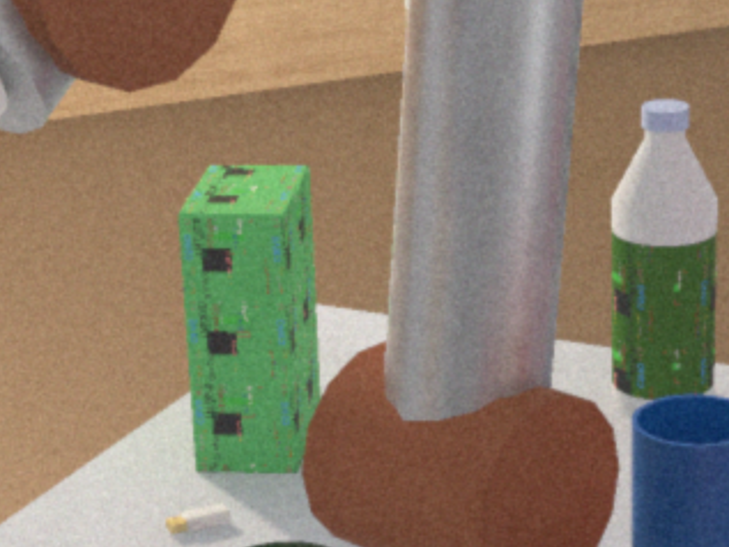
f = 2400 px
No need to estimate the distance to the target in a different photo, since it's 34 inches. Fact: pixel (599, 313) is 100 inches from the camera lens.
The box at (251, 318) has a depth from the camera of 43 inches.
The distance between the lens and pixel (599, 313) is 100 inches.
